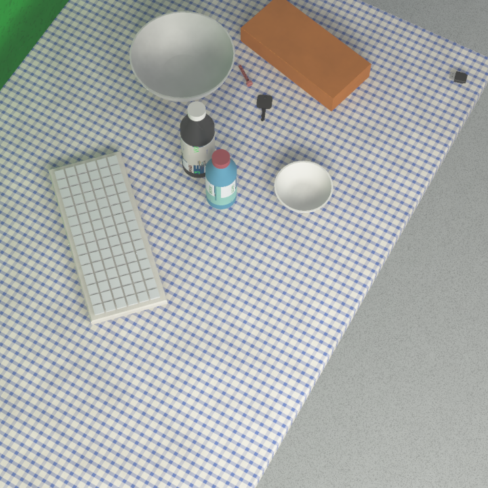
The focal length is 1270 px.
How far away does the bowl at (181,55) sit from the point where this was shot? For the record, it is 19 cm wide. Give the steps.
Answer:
Actual size ≈ 19.0 cm (from the question)
Opposite edges: (129, 56), (234, 56)
Size in pixels = 234 - 129 = 105 px
Distance = focal length · actual size / size in pixels = 1270 · 19.0 / 105 = 229.8 cm
